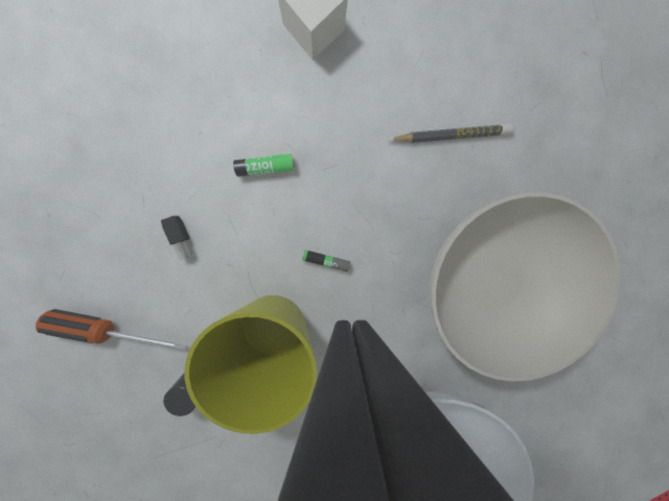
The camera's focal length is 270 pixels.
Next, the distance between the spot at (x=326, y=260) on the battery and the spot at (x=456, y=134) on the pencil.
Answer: Approximately 16 cm.
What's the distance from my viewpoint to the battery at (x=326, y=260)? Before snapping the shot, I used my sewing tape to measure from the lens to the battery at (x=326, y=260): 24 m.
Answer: 24 m can't be right. It looks like about 24.3 cm.
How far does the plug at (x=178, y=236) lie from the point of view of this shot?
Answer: Approximately 23.2 cm.
